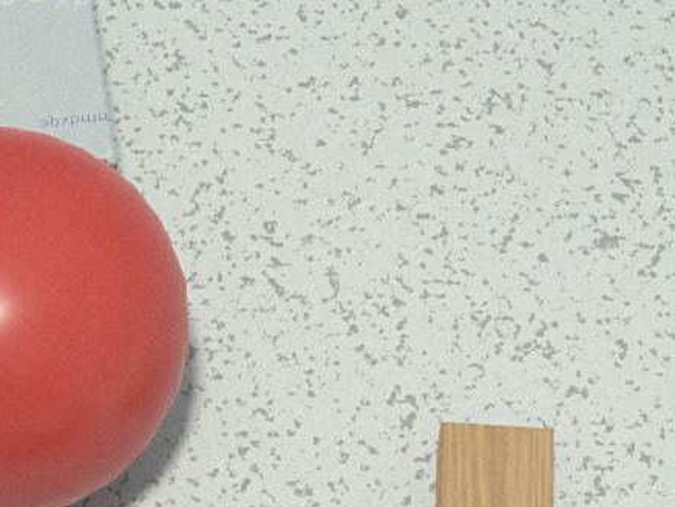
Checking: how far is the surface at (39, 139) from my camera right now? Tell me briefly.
It's roughly 49 cm from the lens.
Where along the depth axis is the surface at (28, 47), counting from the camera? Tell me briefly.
Looks like 55.2 cm.
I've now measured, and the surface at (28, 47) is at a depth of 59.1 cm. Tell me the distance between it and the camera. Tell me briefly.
The depth is 59.1 cm.
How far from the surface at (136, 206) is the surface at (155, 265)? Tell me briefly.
It comes to 1.4 cm.
